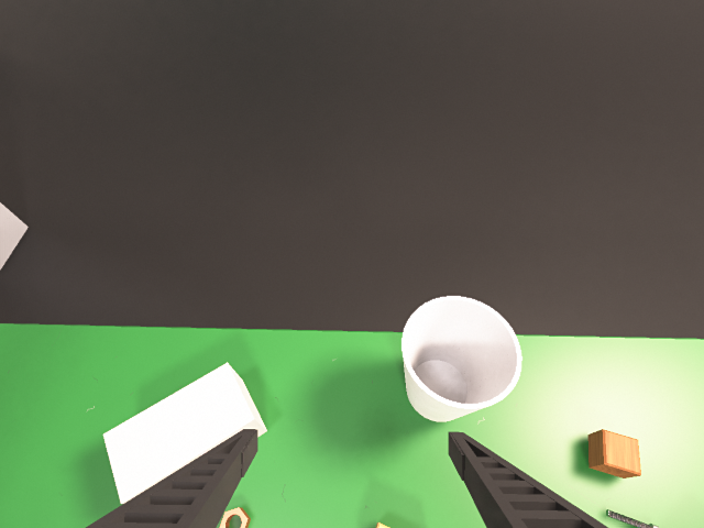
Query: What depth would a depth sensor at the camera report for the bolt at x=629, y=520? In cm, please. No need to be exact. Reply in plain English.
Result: 29 cm or so.
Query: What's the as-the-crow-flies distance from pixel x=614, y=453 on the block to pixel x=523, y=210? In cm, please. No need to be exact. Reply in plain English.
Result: Straight line: 125 cm.
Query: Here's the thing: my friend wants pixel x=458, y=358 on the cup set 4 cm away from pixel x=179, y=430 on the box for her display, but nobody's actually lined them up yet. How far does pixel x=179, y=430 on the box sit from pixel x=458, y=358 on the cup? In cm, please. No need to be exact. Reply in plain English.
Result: That's roughly 24 cm.
